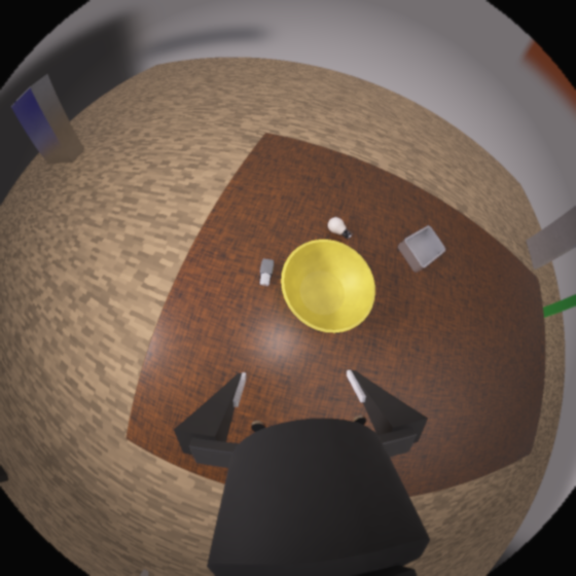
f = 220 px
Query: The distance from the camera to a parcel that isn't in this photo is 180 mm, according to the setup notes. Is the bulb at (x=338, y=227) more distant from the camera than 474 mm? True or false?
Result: false
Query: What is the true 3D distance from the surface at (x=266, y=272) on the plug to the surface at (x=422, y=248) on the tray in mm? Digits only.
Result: 301
